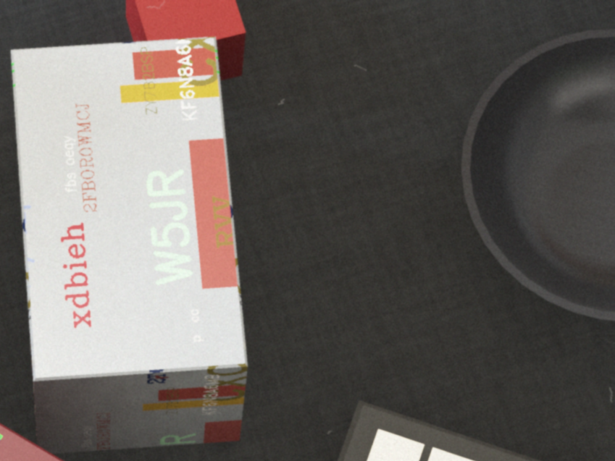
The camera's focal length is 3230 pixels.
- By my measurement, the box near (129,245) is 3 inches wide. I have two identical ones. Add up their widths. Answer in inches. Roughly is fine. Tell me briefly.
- It works out to 6 inches.
